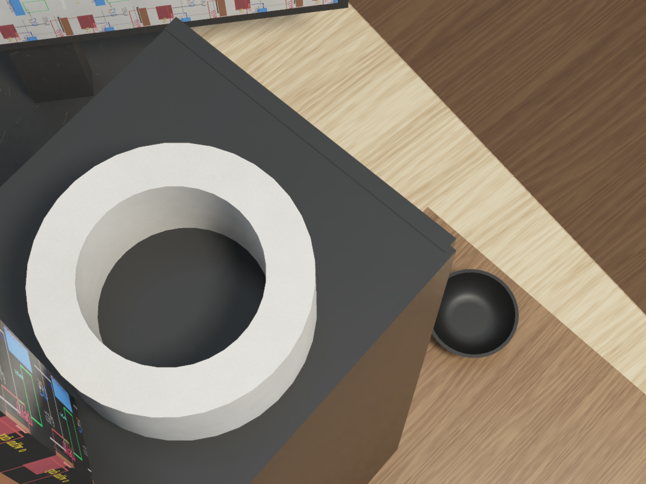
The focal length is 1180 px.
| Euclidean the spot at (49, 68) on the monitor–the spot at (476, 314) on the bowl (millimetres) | 431 |
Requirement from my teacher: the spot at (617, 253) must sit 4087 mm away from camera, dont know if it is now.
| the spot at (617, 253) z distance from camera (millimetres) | 2014 |
